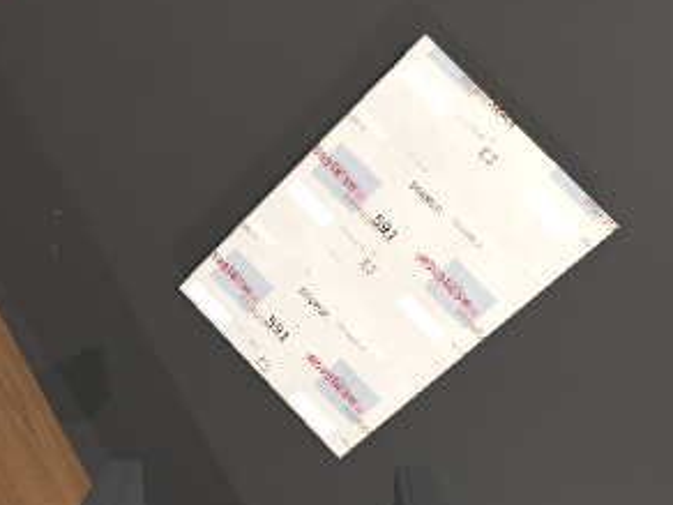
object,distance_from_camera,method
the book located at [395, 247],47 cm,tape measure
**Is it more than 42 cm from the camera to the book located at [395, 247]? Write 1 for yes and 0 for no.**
1

